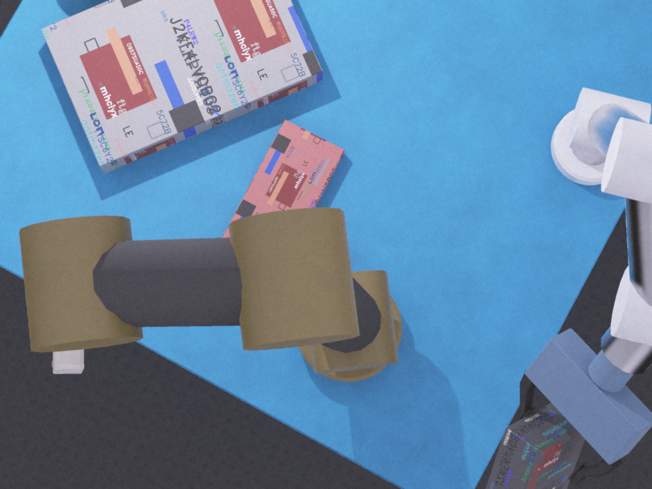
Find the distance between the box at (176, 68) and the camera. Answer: 7.3 feet
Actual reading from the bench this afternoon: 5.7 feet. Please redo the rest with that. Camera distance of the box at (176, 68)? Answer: 5.7 feet
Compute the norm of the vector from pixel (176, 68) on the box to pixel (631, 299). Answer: 1.8 feet
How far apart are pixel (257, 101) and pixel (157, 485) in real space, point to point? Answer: 2.3 feet
